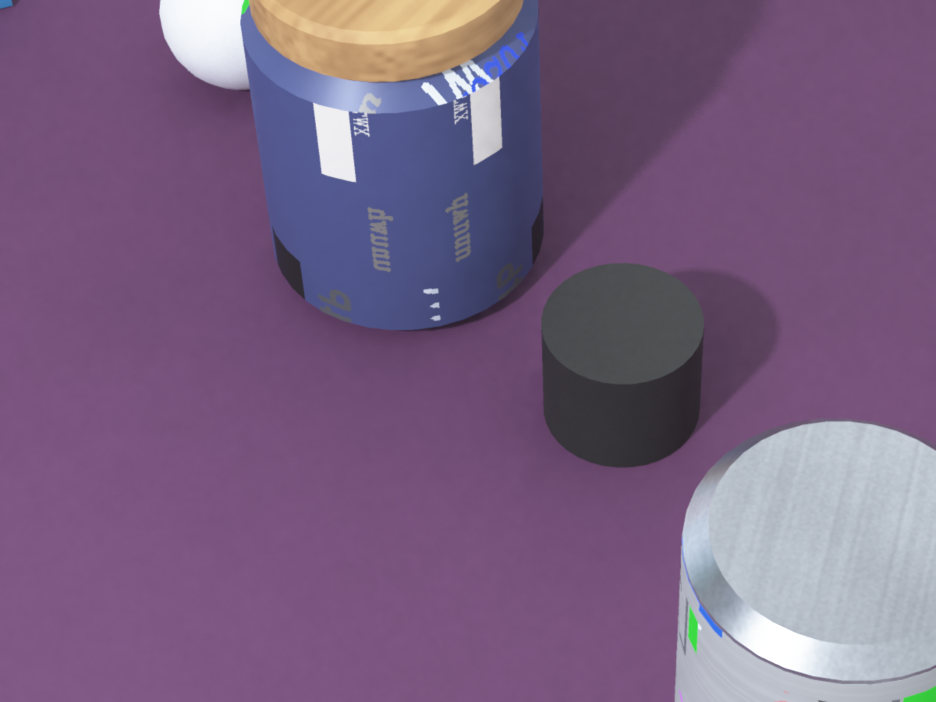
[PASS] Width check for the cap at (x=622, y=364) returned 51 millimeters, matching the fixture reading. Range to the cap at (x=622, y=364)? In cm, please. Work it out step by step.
Real size = 5.1 cm (your figure)
Edge pixels: (542, 365), (701, 365)
Apparent size = 701 - 542 = 159 px
Focal length ≈ 2380 px
Depth = focal length × real size / apparent size = 2380 × 5.1 / 159 = 76.3 cm
